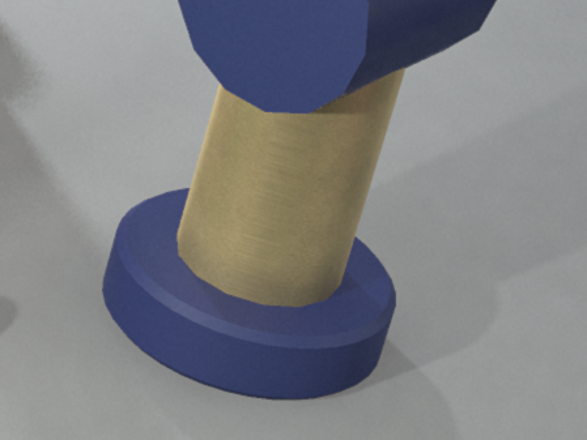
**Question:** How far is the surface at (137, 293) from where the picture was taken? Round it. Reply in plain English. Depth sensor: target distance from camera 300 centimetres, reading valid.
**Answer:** Relative to the camera, the surface at (137, 293) sits at a depth of 300 centimetres.

